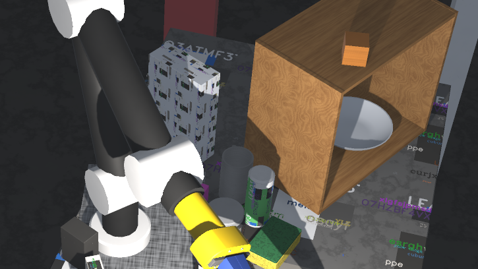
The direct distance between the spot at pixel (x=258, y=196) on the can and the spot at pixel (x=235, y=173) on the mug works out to 0.08 m.
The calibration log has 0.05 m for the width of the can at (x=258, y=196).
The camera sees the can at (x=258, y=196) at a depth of 1.95 m.
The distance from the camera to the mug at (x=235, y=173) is 2 m.
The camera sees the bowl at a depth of 2.24 m.
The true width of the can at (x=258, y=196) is 0.05 m.
